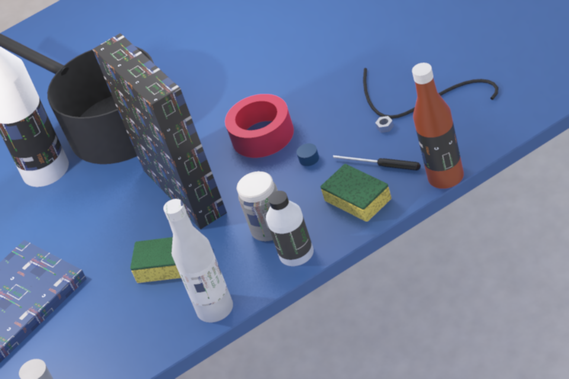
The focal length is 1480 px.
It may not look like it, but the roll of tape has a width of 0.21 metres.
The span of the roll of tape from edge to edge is 0.21 metres.
